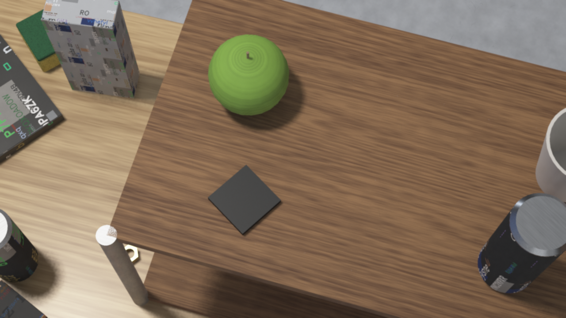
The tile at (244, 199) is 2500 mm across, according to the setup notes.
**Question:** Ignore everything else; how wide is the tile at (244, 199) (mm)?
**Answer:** Roughly 49 mm. The 2500 mm figure must have the wrong number or unit.

